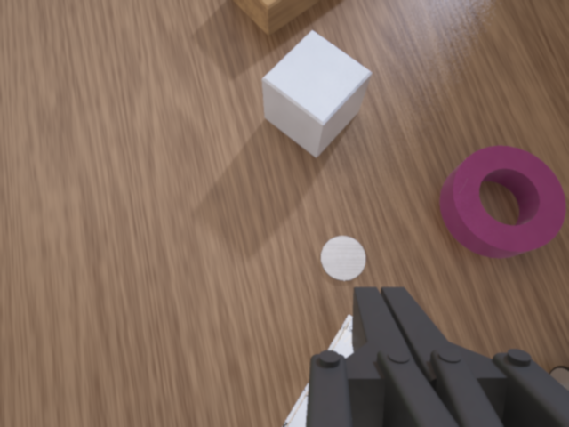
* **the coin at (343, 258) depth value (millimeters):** 221
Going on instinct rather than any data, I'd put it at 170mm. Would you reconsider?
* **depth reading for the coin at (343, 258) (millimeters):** 221
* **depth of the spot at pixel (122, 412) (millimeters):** 200
